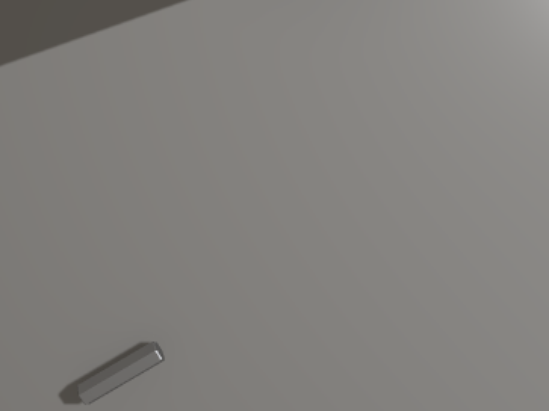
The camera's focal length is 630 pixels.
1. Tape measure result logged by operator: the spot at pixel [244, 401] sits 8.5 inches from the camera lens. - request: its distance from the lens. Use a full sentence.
The camera is separated from the spot at pixel [244, 401] by 8.5 inches.
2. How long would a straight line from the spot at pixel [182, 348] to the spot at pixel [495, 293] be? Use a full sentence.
The 3D distance between the spot at pixel [182, 348] and the spot at pixel [495, 293] comes to 4.1 inches.
